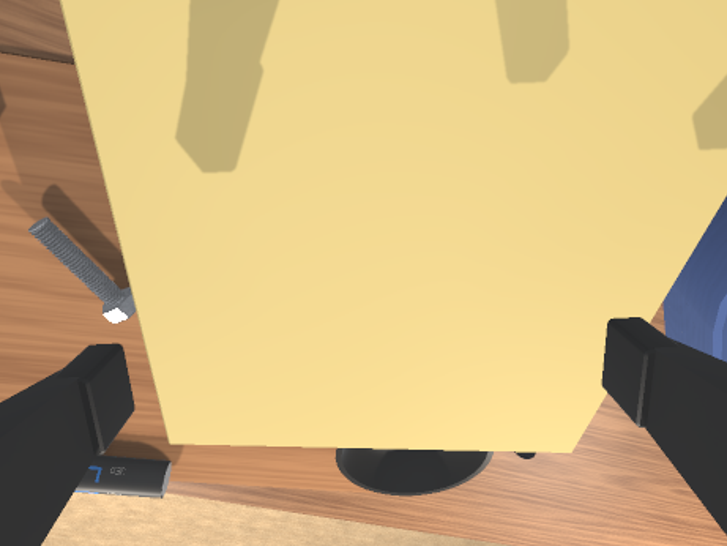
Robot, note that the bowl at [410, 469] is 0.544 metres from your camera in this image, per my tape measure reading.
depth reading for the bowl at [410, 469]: 0.544 metres
